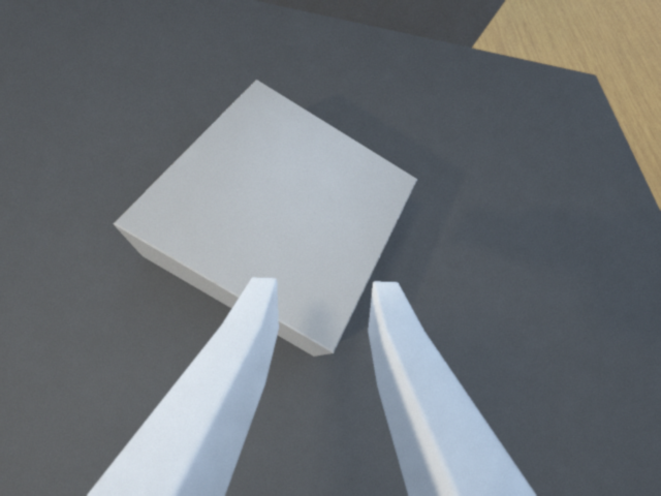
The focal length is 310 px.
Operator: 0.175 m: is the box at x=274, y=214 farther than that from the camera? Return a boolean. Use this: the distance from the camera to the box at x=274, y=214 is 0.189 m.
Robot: true
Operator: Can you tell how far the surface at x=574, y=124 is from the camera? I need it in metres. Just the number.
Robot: 0.395
